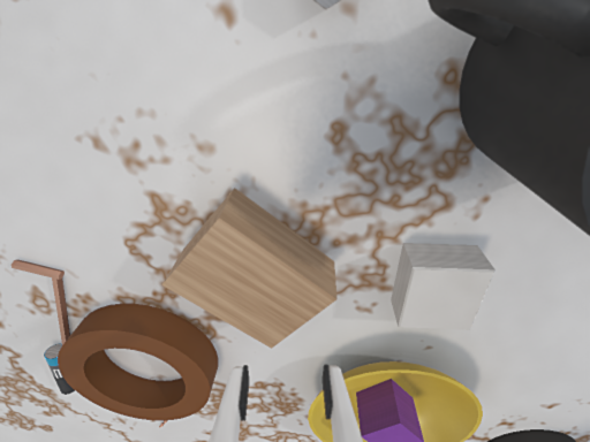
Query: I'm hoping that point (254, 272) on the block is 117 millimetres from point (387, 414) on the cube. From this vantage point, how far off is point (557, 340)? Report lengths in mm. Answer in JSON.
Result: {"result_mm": 225}
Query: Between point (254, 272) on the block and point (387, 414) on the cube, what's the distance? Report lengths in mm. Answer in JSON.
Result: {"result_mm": 161}
